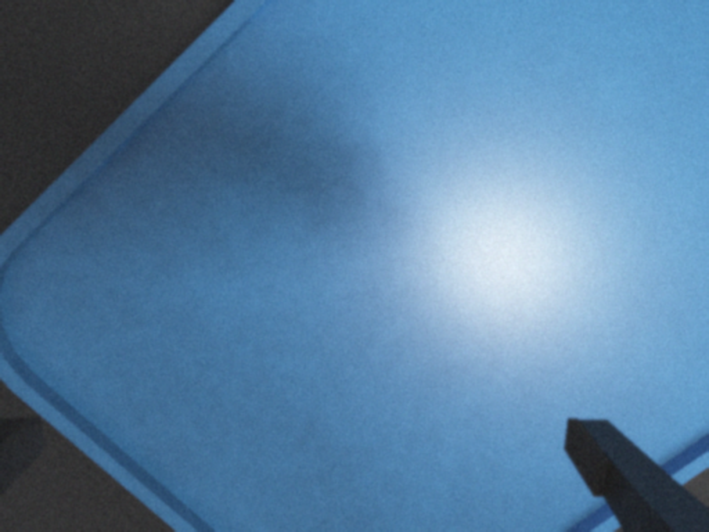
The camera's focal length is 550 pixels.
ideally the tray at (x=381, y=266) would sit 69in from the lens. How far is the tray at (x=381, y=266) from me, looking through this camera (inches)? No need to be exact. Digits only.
9

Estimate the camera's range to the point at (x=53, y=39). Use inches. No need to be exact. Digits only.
8

